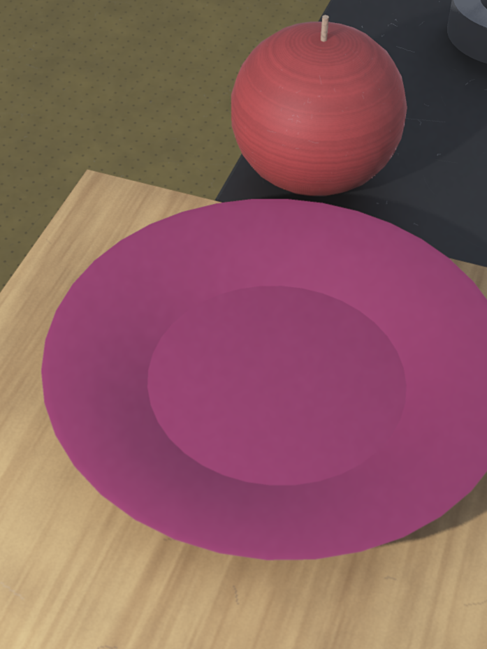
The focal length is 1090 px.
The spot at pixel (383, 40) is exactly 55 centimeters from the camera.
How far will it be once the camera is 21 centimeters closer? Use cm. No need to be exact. 34 centimeters
